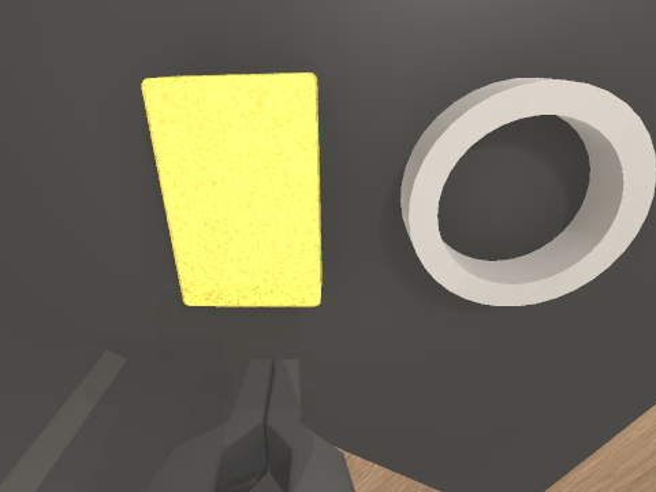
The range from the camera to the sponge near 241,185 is 16.6 cm.
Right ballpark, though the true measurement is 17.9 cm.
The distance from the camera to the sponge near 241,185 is 17.9 cm.
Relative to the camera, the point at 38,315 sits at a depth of 25.1 cm.
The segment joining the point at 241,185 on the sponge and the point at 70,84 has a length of 10.3 cm.
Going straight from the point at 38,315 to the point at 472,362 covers 27.9 cm.
